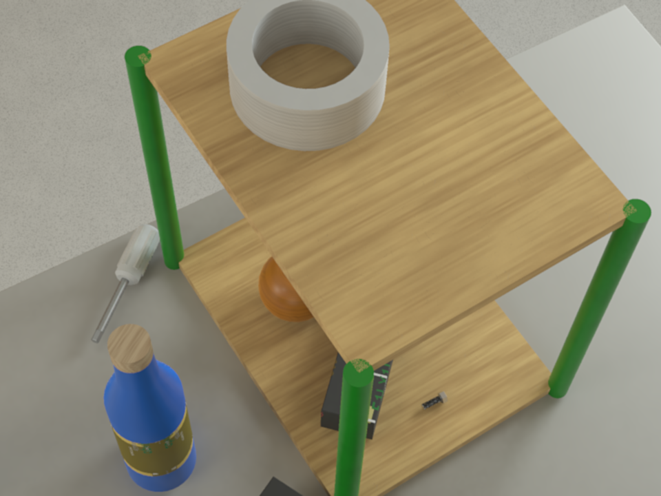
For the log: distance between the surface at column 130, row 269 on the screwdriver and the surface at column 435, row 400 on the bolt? about 11.7 in
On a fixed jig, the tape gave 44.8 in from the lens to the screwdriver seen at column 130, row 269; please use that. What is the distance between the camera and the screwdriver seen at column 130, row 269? 44.8 in
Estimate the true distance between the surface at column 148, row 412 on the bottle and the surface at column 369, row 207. about 9.2 in
